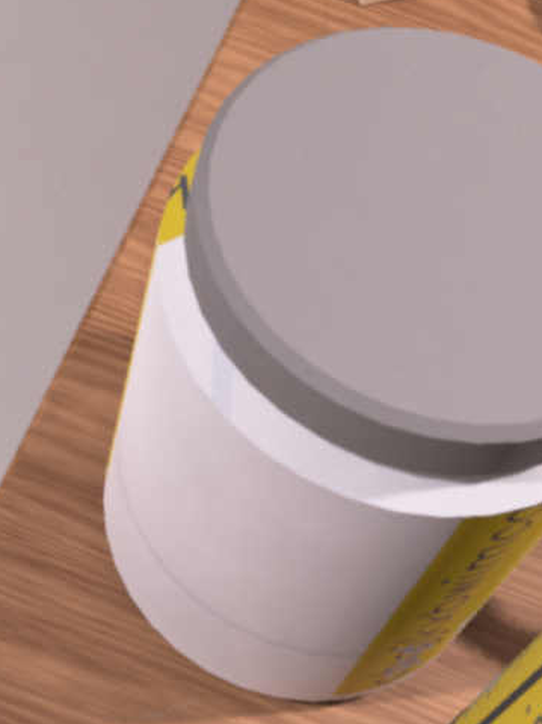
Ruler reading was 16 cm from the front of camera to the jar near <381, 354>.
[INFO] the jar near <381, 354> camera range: 16 cm
